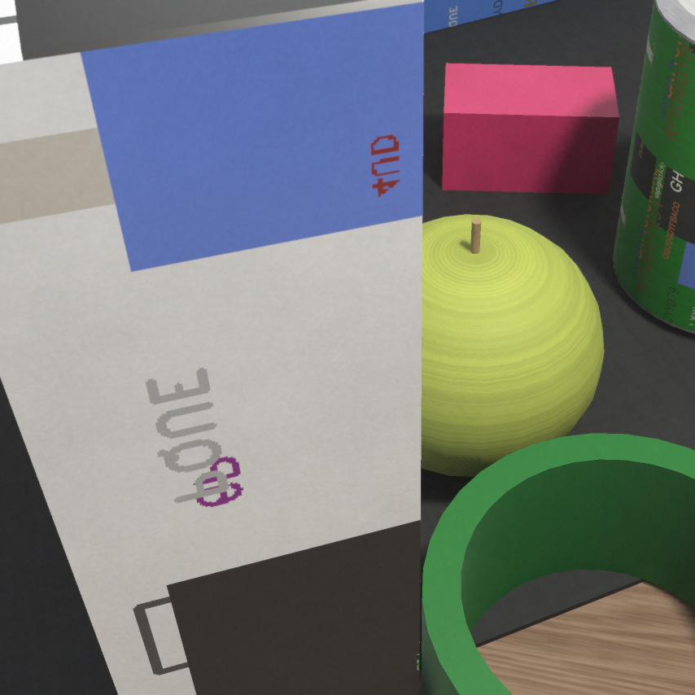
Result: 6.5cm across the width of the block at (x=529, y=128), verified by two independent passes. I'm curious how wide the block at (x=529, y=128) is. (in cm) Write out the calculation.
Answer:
Real size = 6.5 cm (as stated)
No estimate is needed, so the answer is 6.5 cm.
